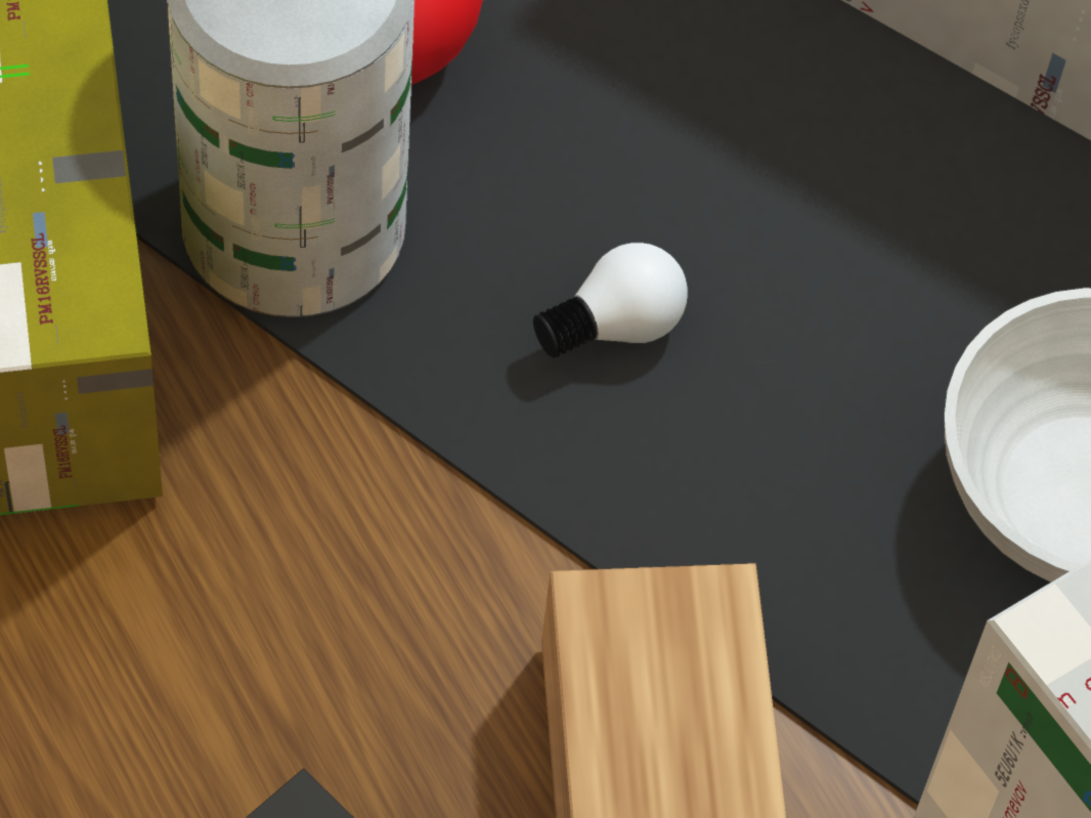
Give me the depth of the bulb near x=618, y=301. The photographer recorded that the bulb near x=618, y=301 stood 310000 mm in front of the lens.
It looks closer to 967 mm, so I'd double-check that 310000 mm.

